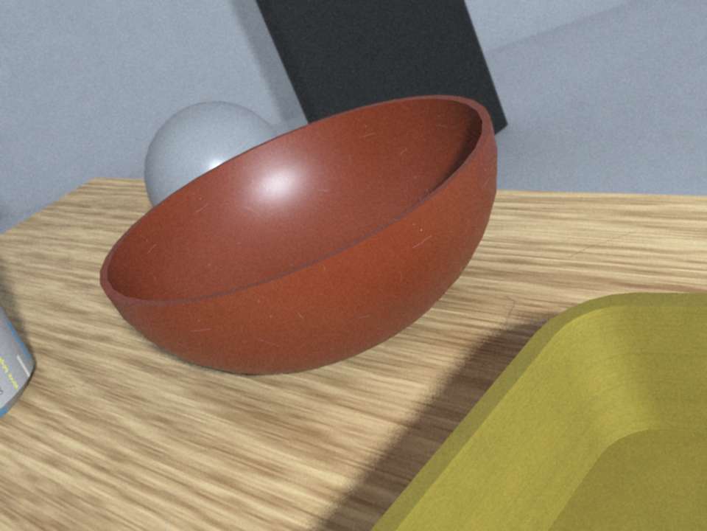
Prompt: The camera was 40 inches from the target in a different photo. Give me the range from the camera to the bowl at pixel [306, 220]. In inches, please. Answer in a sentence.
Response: It's roughly 18 inches from the lens.

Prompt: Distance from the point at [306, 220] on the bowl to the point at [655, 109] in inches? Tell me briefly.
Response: Straight line: 74 inches.

